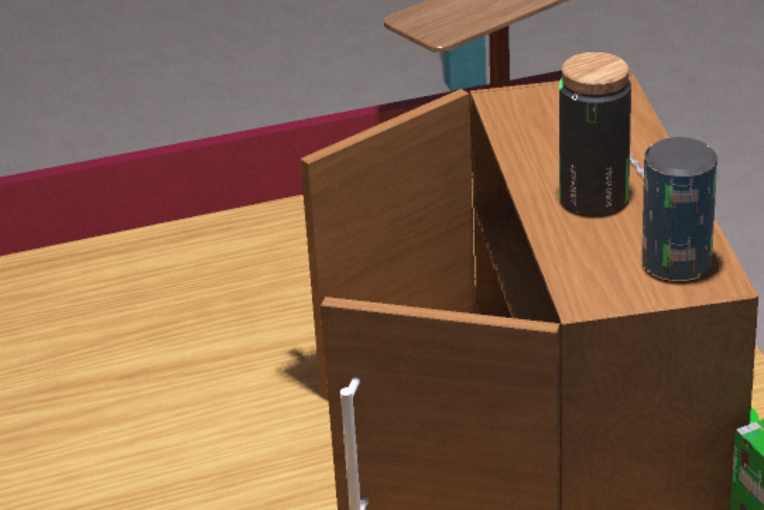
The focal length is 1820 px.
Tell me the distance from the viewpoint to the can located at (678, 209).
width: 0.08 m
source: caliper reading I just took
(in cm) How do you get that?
True size ~ 8.0 cm (from the question)
Edges: (642, 208), (713, 210)
Size in pixels = sqrt((713 - 642)**2 + (210 - 208)**2) = 71 px
Depth = focal length * true size / size in pixels = 1820 * 8.0 / 71 = 205.1 cm
